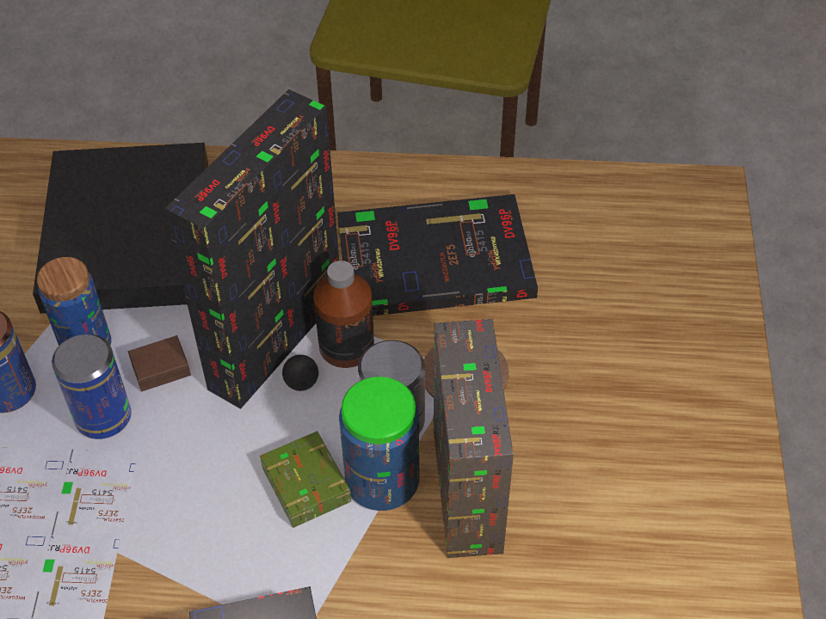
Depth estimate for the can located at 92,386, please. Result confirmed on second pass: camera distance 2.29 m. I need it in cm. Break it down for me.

Distance ~ 229.0 cm (as stated)
So the depth is 229.0 cm.
